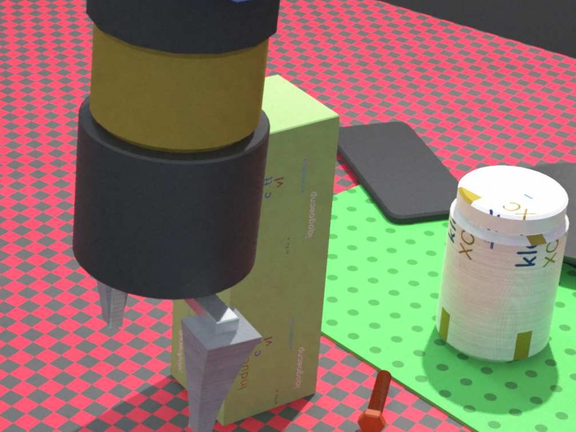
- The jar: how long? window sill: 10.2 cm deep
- Probably 13.4 cm.
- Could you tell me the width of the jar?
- My estimate is 7.8 cm.
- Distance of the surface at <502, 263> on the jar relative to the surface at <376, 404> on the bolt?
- approx 12.6 cm
